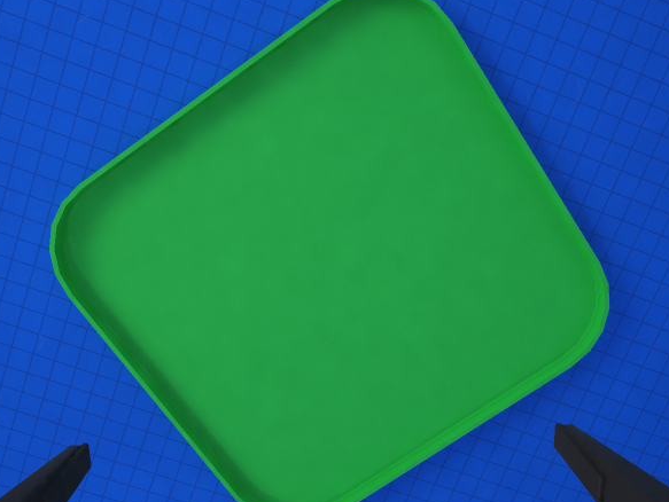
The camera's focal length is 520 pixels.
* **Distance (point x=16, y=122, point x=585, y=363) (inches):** 12.8
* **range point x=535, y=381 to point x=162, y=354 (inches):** 7.9
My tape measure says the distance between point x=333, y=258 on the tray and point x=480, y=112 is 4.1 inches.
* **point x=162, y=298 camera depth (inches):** 10.8
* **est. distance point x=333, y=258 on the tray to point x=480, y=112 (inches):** 4.1
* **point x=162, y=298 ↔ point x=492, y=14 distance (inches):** 8.7
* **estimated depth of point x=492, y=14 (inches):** 10
